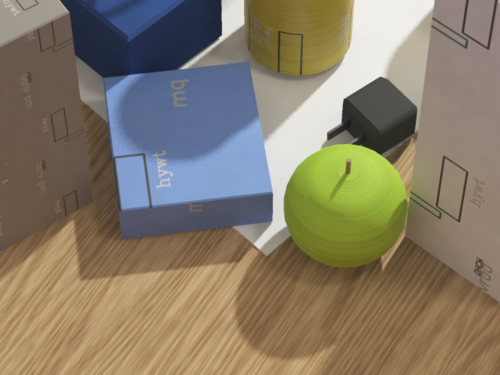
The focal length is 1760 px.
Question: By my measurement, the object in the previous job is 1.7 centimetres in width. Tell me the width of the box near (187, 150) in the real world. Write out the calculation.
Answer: Distance ≈ 92.5 cm
Opposite edges: (112, 158), (263, 141)
Apparent span = sqrt((263 - 112)^2 + (158 - 141)^2) = 152 px
Physical span = distance * apparent span / focal length = 92.5 * 152 / 1760 = 8.0 cm
